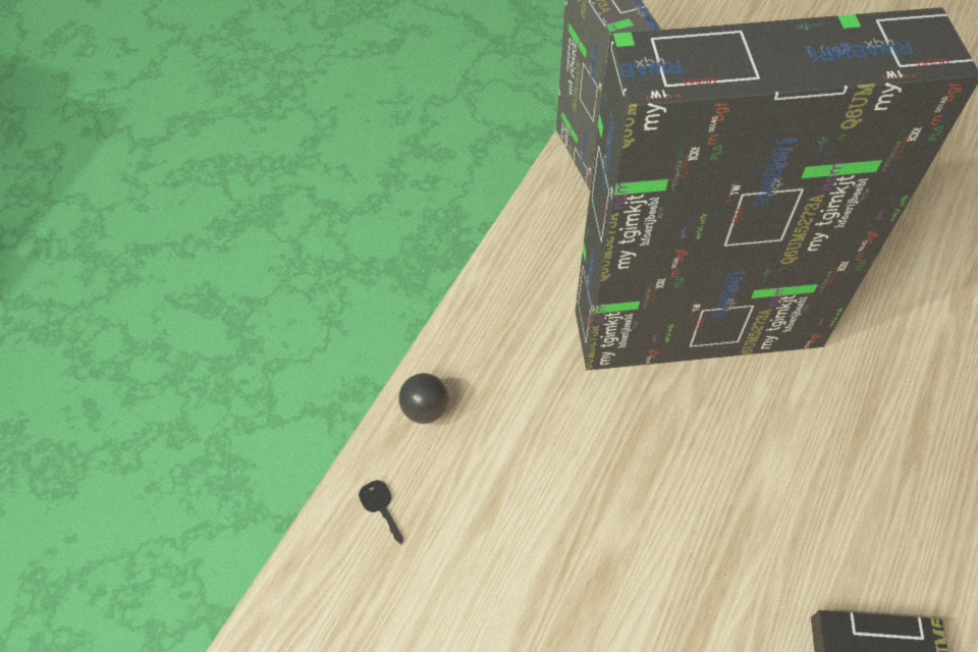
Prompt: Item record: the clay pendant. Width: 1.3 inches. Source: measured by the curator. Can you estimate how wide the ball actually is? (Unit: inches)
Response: 1.5

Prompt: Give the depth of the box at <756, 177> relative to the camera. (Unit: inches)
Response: 21.8

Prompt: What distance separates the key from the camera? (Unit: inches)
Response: 26.6

